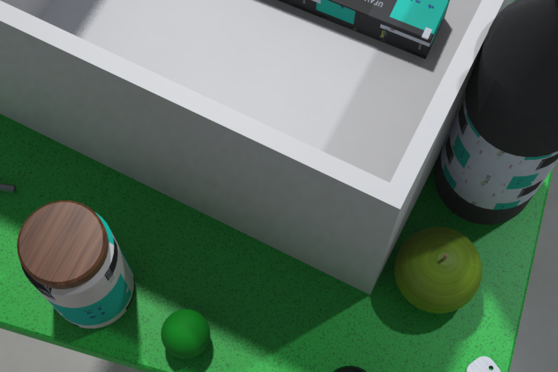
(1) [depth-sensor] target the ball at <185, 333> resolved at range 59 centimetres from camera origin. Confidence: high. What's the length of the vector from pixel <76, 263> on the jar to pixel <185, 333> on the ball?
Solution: 9.4 centimetres.
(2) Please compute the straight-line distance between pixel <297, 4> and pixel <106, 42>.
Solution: 13.7 centimetres.
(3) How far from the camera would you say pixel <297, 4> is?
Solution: 69.5 centimetres.
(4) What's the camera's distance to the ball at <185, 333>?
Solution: 59 centimetres.
